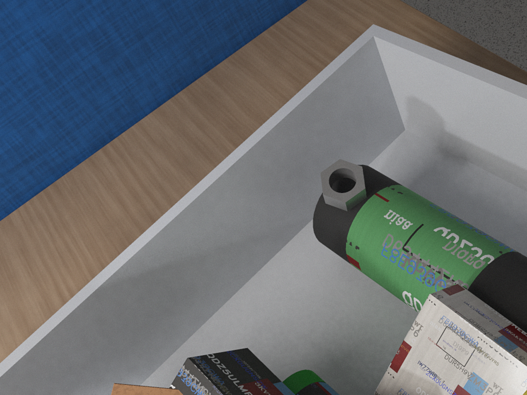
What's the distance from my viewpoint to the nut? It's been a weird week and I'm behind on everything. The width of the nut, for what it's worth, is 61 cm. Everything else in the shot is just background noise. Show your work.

61 cm can't be right, so I'll go by the picture.
Actual span ≈ 3.2 cm
Opposite edges: (322, 188), (364, 182)
Span in pixels = √((364 - 322)² + (188 - 182)²) = 42 px
Focal length ≈ 770 px
Depth = focal length · actual span / span in pixels = 770 · 3.2 / 42 = 58.7 cm
